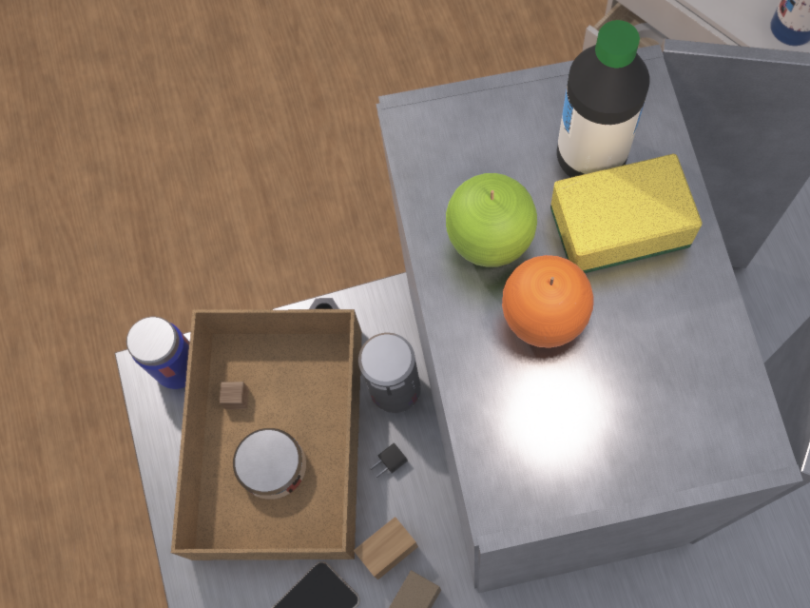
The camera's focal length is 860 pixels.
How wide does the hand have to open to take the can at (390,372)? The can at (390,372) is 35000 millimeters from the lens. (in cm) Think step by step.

35000 millimeters can't be right, so I'll go by the picture.
Depth ≈ 99.5 cm
Endpoints: (365, 381), (415, 364)
Span in the image = √((415 − 365)² + (381 − 364)²) = 53 px
Real span = depth × span in the image ÷ focal length = 99.5 × 53 ÷ 860 = 6.1 cm
